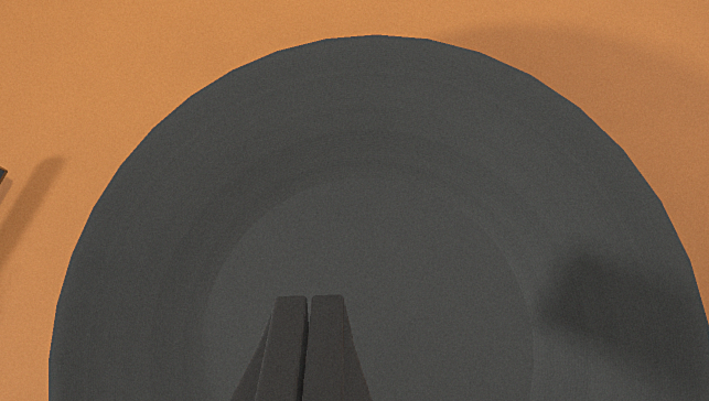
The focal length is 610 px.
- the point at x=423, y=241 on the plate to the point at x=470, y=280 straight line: 0.017 meters
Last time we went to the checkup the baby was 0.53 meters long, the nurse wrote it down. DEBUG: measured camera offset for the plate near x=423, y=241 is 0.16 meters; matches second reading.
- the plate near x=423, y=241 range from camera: 0.16 meters
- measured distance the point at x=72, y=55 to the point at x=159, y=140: 0.067 meters
